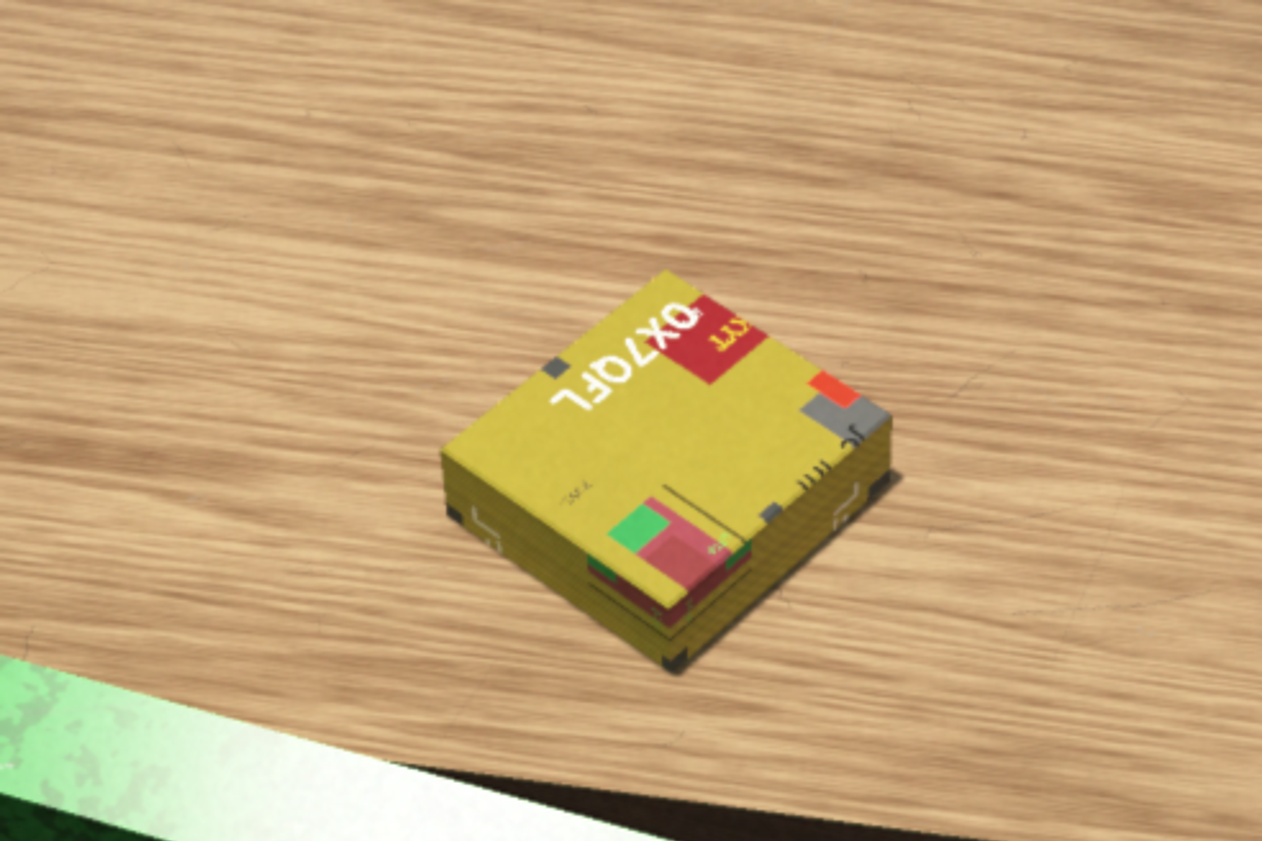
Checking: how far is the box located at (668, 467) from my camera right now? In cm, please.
Roughly 86.3 cm.
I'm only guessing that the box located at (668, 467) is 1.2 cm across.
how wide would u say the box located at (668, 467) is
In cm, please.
Roughly 8.4 cm.
